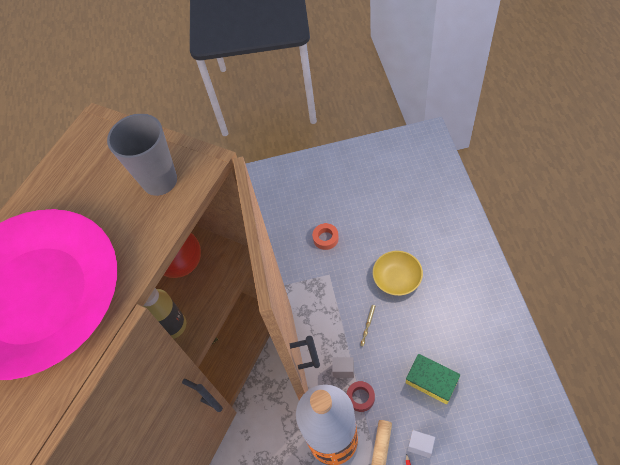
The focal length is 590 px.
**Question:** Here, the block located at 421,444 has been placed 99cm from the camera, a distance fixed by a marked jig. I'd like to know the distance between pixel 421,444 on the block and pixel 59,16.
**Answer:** Approx. 276cm.

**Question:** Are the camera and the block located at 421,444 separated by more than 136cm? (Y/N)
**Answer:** N.

